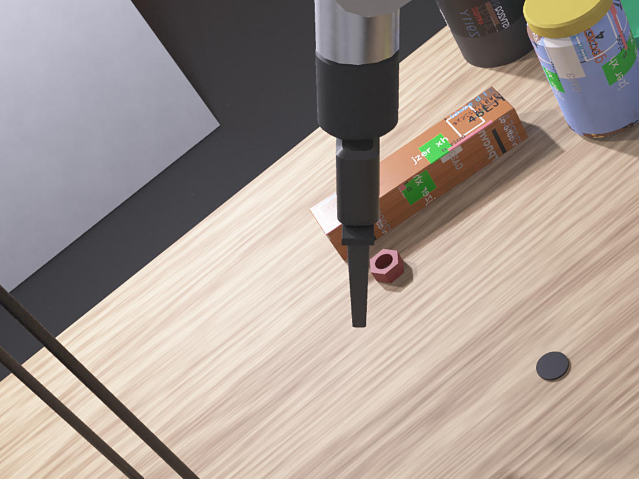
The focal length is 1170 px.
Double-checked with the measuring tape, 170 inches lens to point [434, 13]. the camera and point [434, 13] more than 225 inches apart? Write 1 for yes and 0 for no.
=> 0
